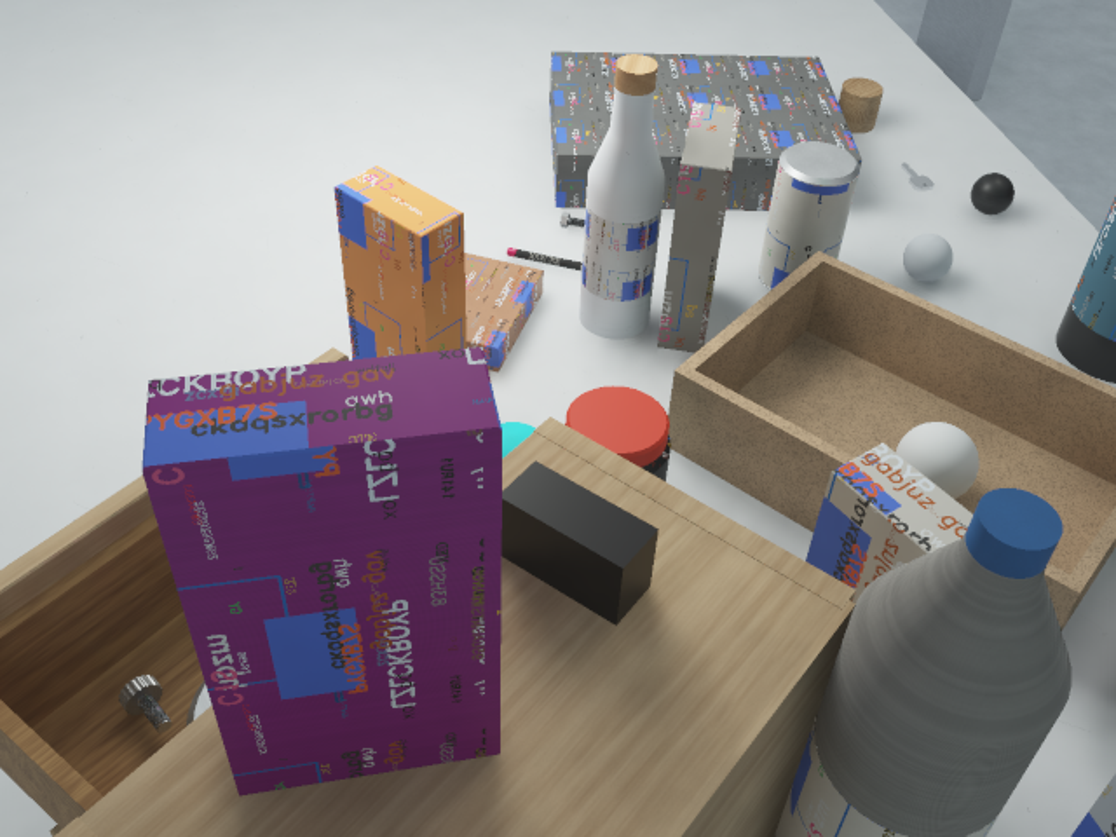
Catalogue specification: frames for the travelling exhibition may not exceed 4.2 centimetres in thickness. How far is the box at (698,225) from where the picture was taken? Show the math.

Physical size ≈ 3.7 cm
Edges: (673, 223), (721, 231)
Size in pixels = √((721 - 673)² + (231 - 223)²) = 49 px
Focal length ≈ 1160 px
Distance from the camera = focal length · physical size / size in pixels = 1160 · 3.7 / 49 = 87.6 cm
